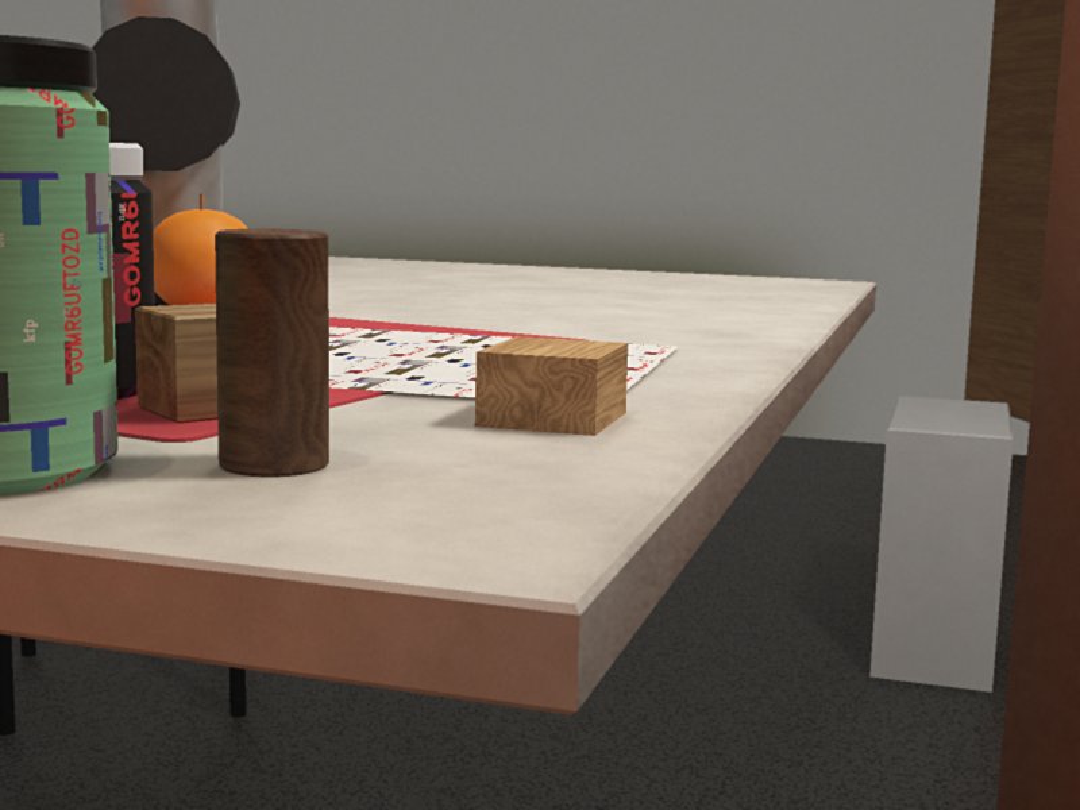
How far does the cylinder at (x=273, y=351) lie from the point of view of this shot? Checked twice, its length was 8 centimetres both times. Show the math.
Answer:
Physical span: about 8.0 cm (as stated)
Edges: (272, 230), (272, 475)
Span in the image = 475 - 230 = 245 px
Focal length: about 1400 px
Depth = focal length * physical span / span in the image = 1400 * 8.0 / 245 = 45.7 cm
